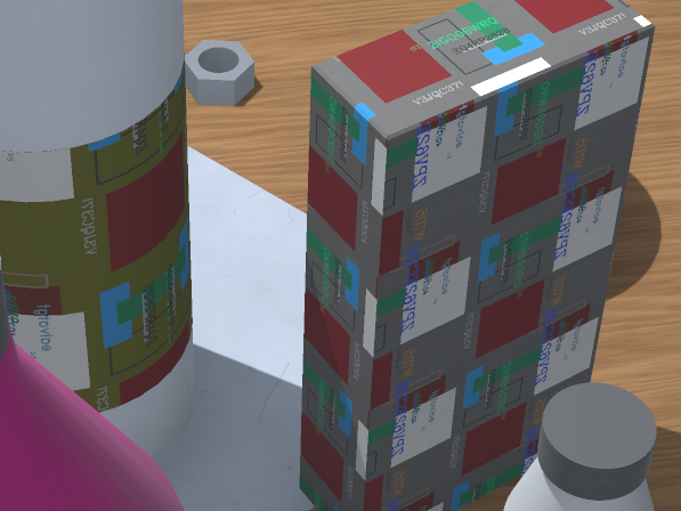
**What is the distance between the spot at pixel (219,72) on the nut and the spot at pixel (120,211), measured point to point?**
254 mm

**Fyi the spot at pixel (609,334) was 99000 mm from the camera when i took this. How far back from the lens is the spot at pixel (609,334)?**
Roughly 742 mm. The 99000 mm figure must have the wrong number or unit.

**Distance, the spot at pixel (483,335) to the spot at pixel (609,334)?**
134 mm

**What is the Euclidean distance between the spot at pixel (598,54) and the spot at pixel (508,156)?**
38 mm

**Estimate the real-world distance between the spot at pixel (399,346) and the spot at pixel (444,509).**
97 mm

